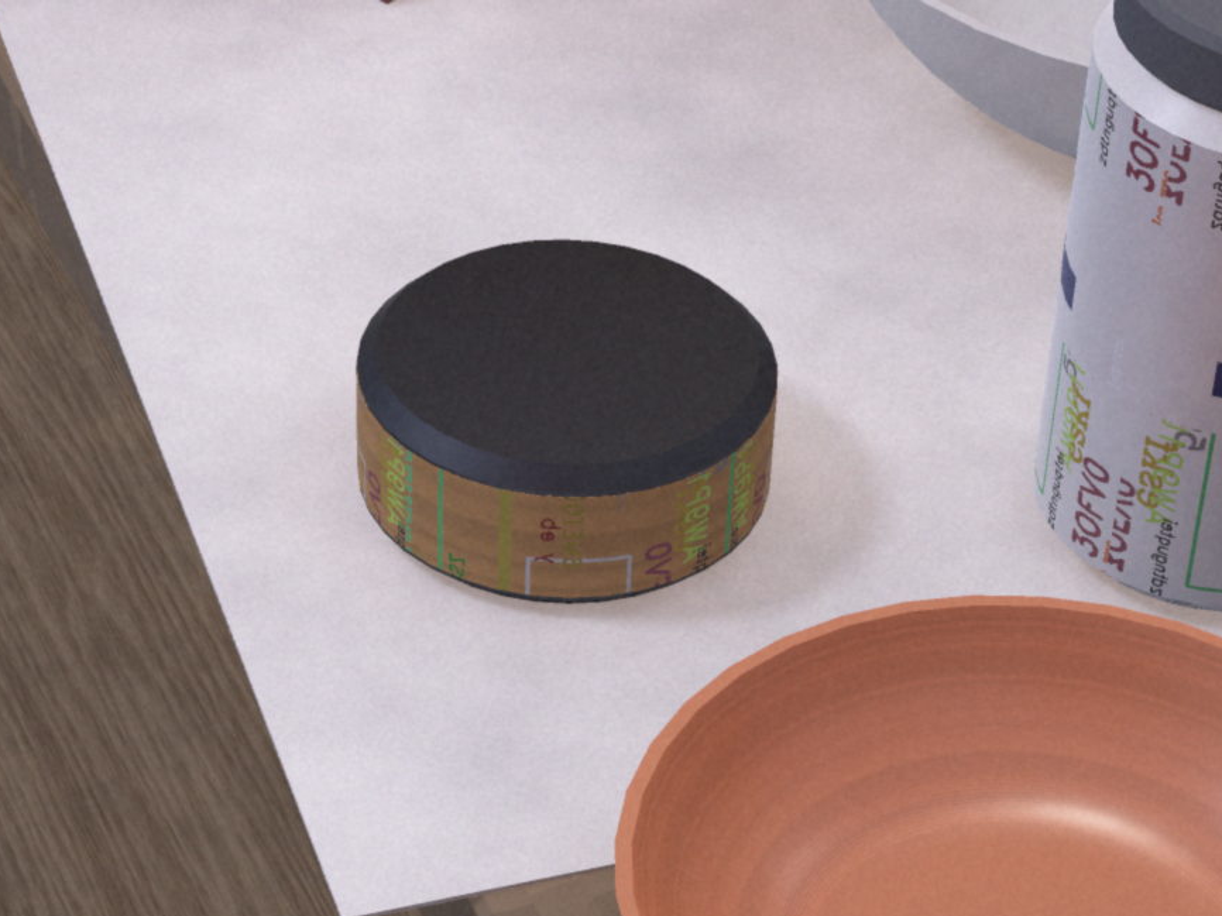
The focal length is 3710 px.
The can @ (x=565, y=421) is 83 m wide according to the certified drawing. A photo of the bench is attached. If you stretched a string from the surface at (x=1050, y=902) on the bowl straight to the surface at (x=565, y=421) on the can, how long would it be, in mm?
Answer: 138 millimeters
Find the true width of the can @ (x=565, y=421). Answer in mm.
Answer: 83 m can't be right. It looks like about 83 millimeters.
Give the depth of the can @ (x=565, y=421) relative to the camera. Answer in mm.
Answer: 726 millimeters
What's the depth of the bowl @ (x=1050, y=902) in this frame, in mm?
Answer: 674 millimeters
